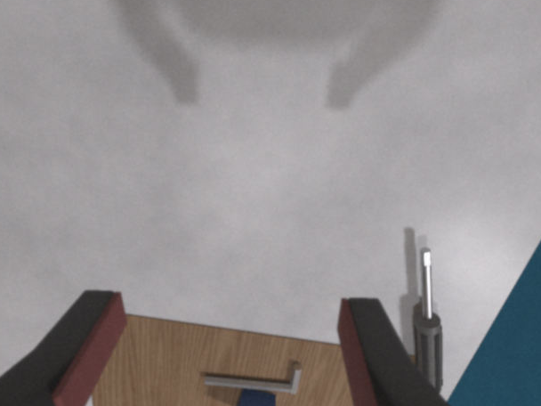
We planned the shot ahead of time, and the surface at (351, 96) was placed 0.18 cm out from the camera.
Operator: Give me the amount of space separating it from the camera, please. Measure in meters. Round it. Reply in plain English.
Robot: It looks closer to 0.18 metres, so I'd double-check that 0.18 cm.
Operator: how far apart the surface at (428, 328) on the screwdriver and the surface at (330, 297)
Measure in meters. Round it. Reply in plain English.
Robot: 0.07 metres
